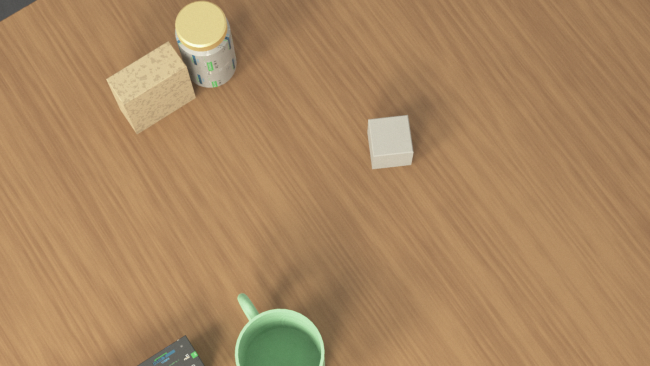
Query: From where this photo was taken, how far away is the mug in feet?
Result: It's 4.2 feet away.
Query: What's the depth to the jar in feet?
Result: 4.2 feet from the camera.
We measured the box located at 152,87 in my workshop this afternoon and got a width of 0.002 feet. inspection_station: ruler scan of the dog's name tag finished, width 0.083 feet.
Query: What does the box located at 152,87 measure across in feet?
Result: Roughly 0.3 feet. The 0.002 feet figure must have the wrong number or unit.
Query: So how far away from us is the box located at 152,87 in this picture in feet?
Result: The camera is 4.2 feet from the box located at 152,87.
